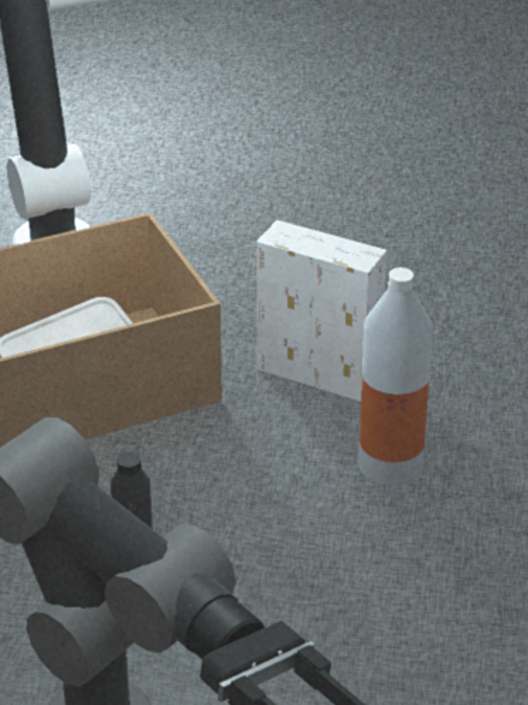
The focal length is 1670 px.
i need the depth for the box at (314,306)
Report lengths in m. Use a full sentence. The range from the camera to the box at (314,306) is 2.33 m.
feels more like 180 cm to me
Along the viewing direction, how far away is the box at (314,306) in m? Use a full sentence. Seen from the camera, the box at (314,306) lies at a depth of 2.33 m.
